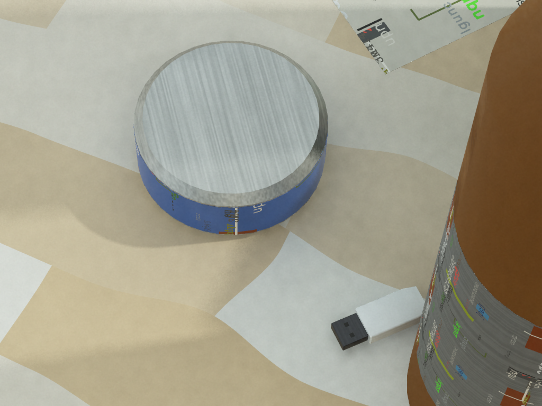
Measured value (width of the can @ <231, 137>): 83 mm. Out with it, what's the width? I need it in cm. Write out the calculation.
Physical size ≈ 8.3 cm, as given
There's nothing to calculate: the width is 8.3 cm.
